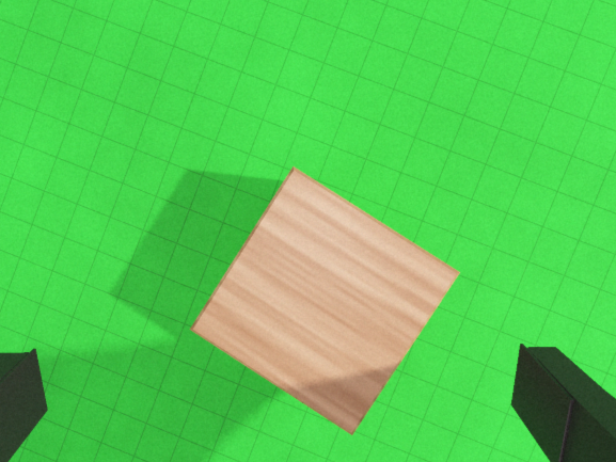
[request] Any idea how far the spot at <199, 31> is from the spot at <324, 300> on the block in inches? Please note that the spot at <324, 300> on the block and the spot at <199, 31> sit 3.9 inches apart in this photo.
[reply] 3.9 inches
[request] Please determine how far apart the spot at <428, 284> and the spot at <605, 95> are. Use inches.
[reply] 3.7 inches
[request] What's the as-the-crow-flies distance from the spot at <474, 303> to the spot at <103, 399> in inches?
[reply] 4.9 inches
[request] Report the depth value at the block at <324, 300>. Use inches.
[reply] 4.2 inches
